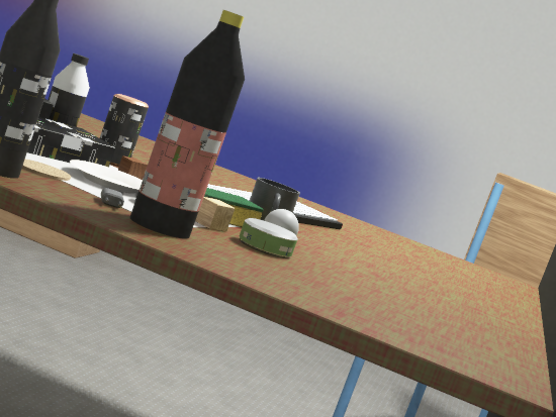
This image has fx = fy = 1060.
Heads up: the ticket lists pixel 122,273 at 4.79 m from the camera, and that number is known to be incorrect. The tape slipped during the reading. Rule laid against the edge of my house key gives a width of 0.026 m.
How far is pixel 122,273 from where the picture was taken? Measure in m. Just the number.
3.96

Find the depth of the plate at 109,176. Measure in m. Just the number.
1.71

